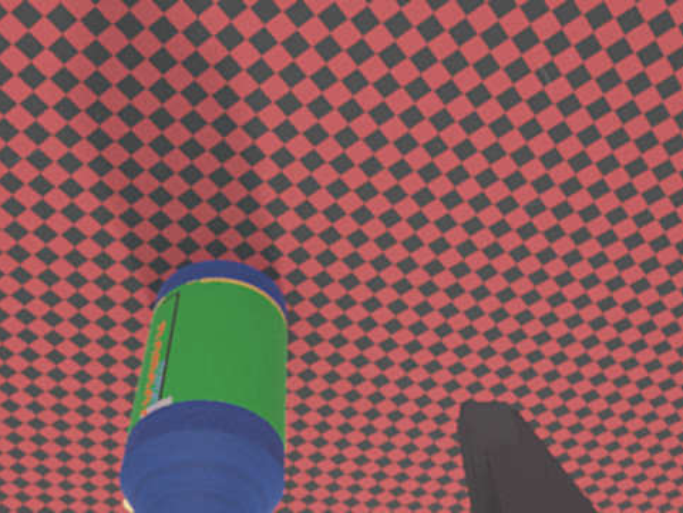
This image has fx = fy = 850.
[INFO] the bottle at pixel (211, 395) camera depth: 14 in
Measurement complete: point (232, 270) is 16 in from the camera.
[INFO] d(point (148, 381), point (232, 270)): 3 in
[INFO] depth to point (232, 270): 16 in
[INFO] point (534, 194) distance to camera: 16 in
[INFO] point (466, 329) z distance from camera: 18 in
